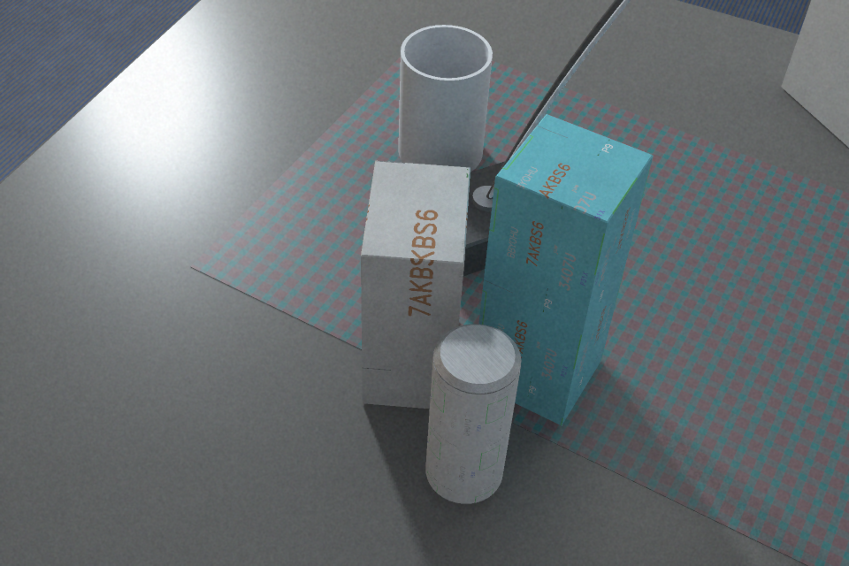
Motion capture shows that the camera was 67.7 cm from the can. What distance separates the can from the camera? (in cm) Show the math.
Depth ≈ 67.7 cm (as stated)
So the depth is 67.7 cm.
